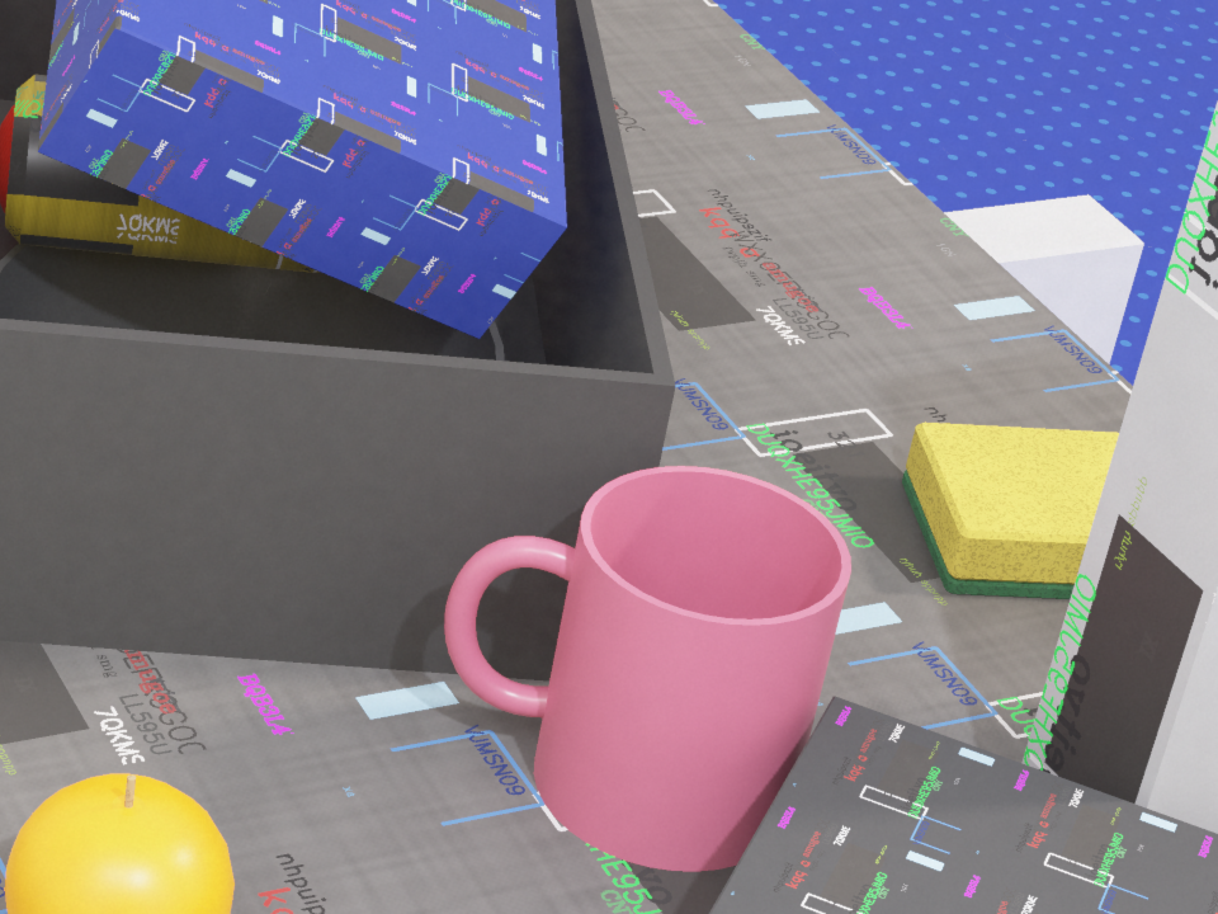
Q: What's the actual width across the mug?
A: Roughly 0.12 m
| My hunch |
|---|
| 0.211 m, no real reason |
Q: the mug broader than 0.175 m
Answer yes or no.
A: No
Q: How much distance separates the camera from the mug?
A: Roughly 1.005 m
